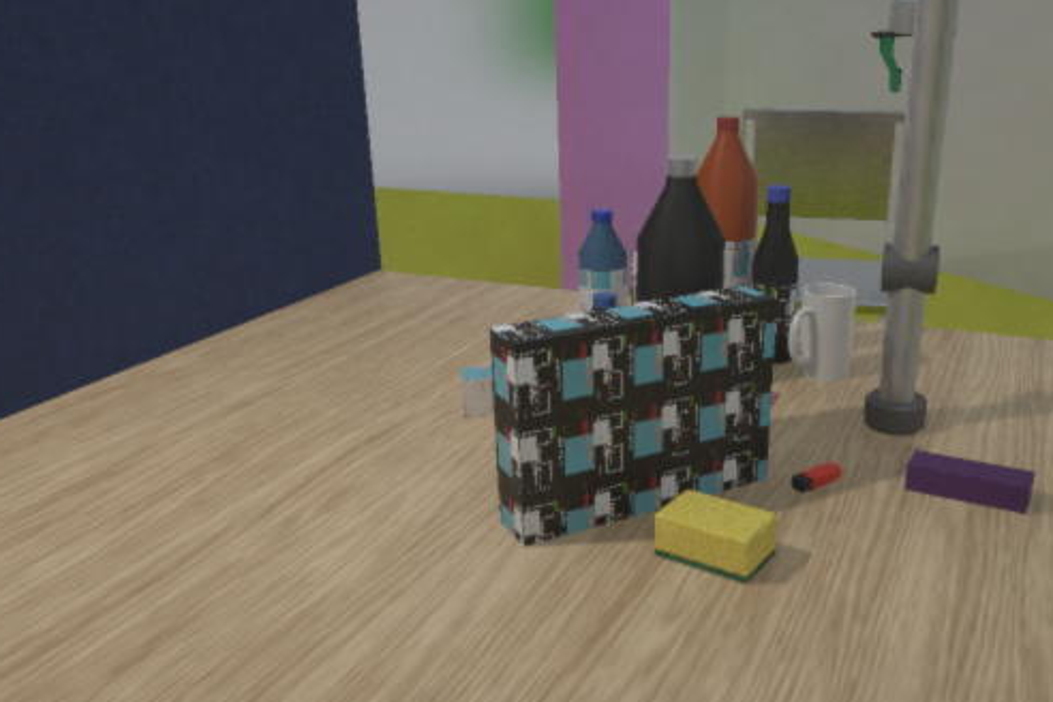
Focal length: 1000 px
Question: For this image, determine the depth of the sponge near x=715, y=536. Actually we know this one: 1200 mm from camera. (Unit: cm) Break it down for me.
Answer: Depth ≈ 120.0 cm, as given
So the depth is 120.0 cm.
